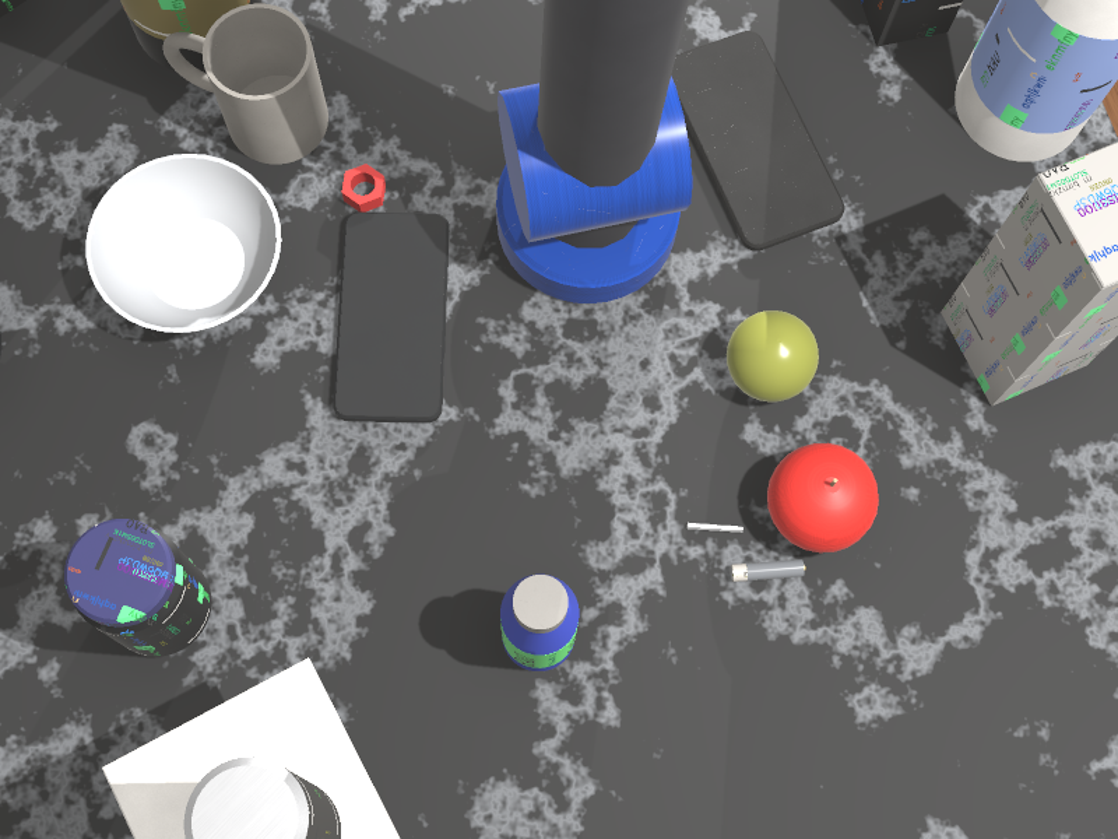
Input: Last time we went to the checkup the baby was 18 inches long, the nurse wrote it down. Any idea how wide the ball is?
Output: Looks like 2.2 inches.
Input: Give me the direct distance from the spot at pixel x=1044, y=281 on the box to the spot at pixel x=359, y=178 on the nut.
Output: roughly 17.3 inches
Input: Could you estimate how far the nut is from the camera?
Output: Approximately 40.4 inches.
